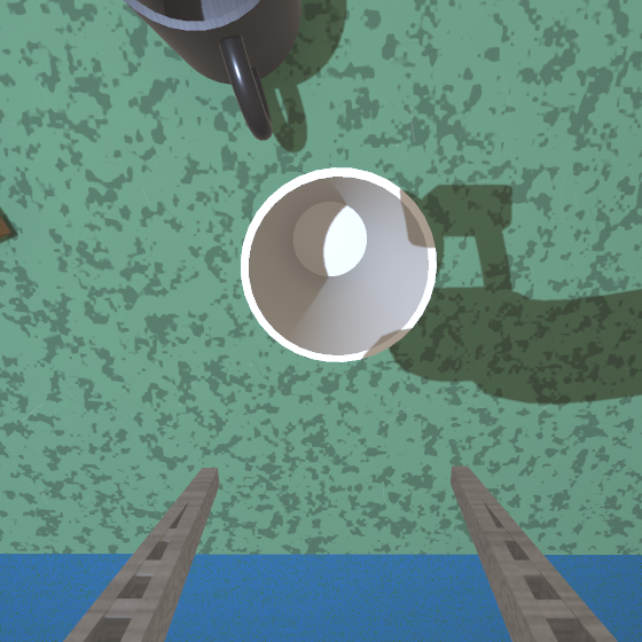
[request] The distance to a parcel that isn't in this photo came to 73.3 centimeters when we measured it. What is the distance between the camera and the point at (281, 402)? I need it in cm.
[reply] Somewhere near 29.4 centimeters.
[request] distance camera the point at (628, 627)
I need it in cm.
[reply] That's 148.7 centimeters.
